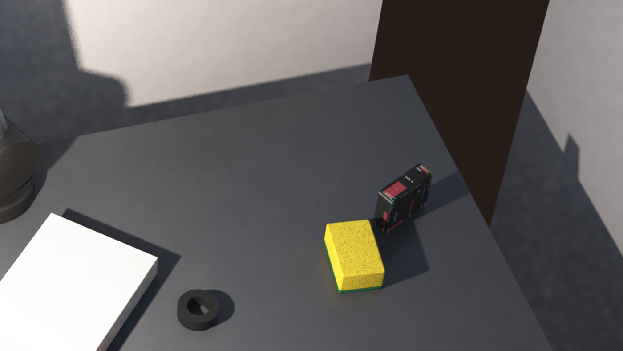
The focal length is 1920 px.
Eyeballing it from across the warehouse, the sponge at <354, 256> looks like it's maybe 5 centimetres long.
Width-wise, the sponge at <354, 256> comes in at 7 centimetres.
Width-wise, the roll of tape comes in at 6 centimetres.
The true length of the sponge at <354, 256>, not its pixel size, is 10 centimetres.
